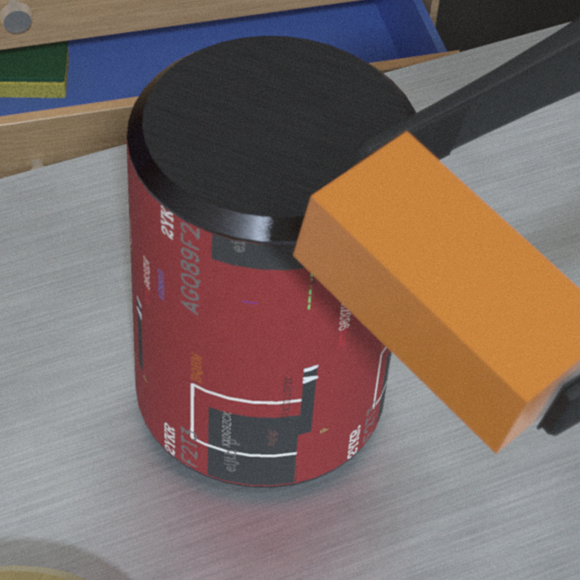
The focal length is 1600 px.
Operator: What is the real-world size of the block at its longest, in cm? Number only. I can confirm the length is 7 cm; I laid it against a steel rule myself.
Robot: 7
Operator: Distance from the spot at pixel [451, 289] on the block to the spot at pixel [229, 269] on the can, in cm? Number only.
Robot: 14
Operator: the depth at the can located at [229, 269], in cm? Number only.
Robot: 49
